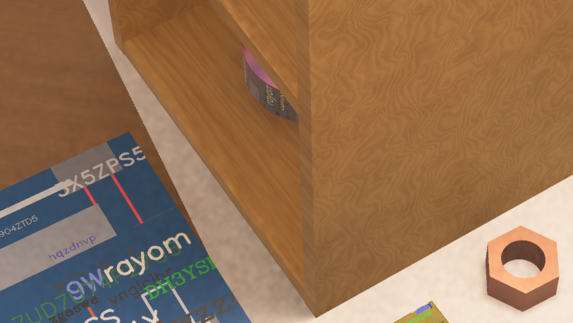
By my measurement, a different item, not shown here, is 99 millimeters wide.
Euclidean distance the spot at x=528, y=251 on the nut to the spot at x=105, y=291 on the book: 238 millimeters
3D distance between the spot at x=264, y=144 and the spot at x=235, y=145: 17 millimeters
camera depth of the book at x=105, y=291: 987 millimeters
